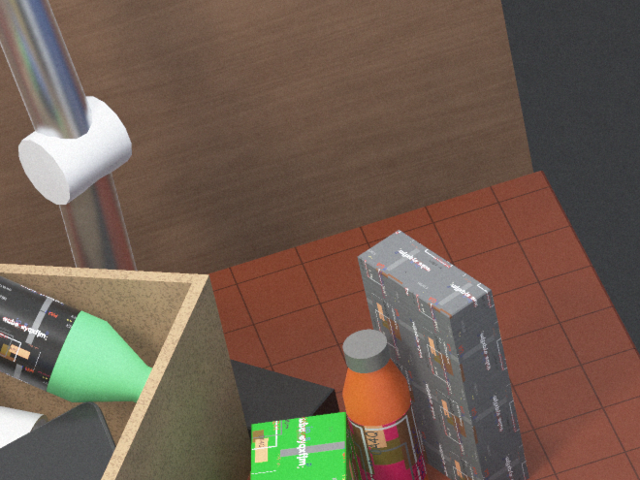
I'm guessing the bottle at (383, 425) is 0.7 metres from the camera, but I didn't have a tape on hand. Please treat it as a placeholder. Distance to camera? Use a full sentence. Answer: In camera coordinates, the bottle at (383, 425) has a depth of 3.22 metres.
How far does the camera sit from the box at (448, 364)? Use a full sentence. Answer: The range from the camera to the box at (448, 364) is 3.19 metres.
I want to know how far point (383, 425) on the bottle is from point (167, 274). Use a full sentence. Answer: Point (383, 425) on the bottle and point (167, 274) are 0.18 metres apart.
